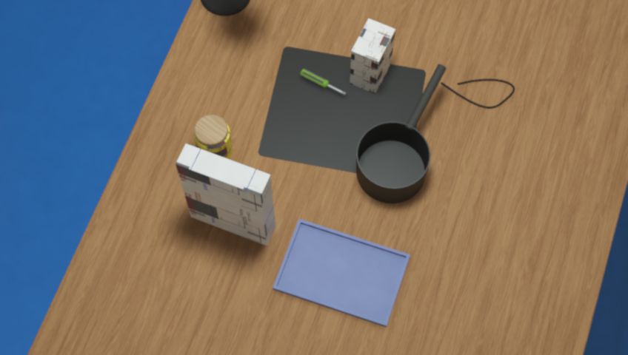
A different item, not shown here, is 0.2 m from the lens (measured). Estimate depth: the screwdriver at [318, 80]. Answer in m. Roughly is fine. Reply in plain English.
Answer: It's 2.6 m away.
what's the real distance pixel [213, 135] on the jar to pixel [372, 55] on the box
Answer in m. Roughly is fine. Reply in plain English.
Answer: It comes to 0.4 m.
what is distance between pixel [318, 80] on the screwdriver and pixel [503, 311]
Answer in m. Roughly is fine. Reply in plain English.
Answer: I'd say 0.7 m.
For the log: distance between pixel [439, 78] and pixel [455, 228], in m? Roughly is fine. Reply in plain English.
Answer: I'd say 0.4 m.
